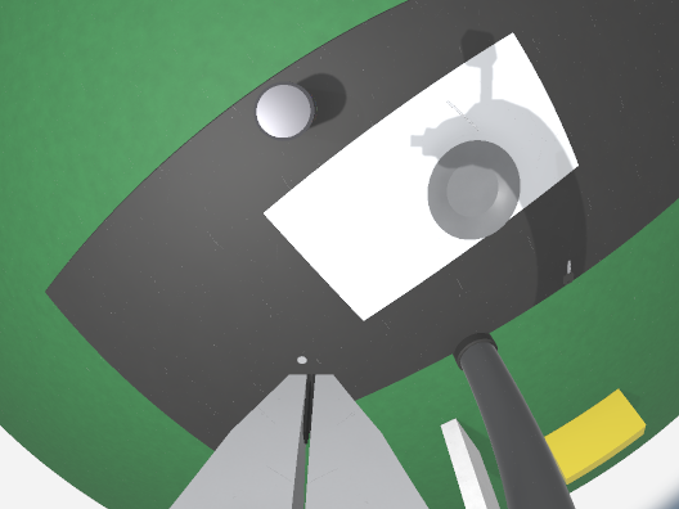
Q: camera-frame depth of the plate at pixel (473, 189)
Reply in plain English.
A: Roughly 49.6 centimeters from the viewpoint.
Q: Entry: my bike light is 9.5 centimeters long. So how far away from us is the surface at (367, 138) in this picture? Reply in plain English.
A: That's 46.5 centimeters.
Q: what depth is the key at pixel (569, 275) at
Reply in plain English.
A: 57.6 centimeters or so.
